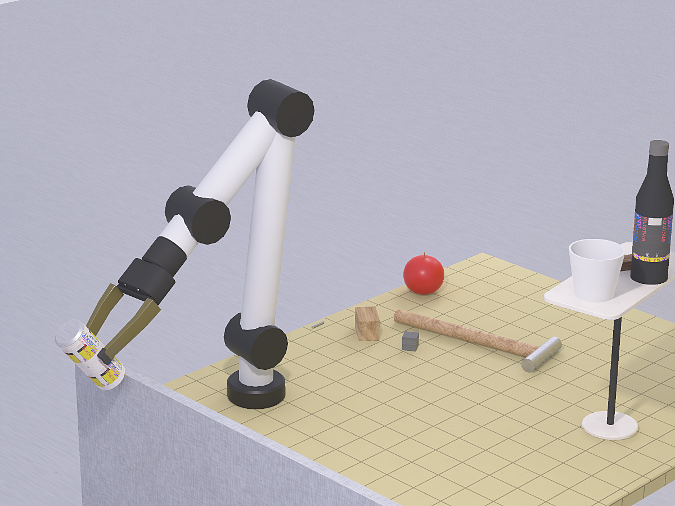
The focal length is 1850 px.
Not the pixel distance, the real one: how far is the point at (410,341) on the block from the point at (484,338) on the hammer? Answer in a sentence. I get 0.14 meters.
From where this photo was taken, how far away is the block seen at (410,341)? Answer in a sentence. The depth is 3.37 meters.
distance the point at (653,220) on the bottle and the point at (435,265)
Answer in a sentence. That's roughly 0.72 meters.
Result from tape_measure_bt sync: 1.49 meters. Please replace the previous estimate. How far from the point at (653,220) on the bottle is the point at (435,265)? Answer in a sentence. You said it's 1.49 meters.
